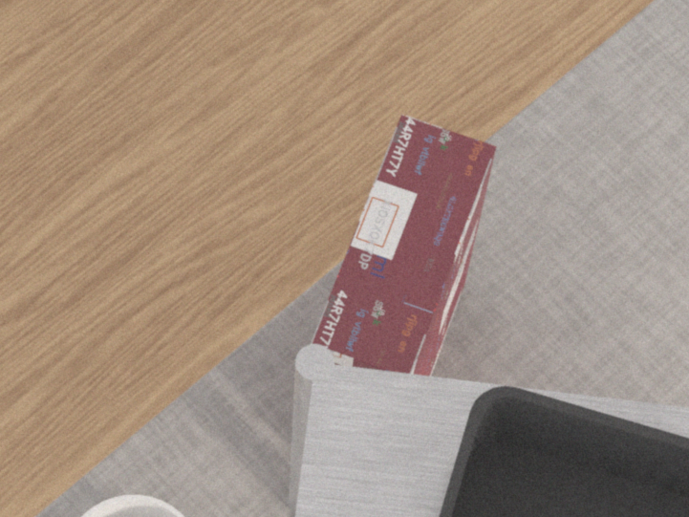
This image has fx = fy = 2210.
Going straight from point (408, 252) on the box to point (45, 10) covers 131 centimeters.
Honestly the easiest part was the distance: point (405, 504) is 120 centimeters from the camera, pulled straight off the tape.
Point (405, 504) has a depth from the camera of 120 centimeters.
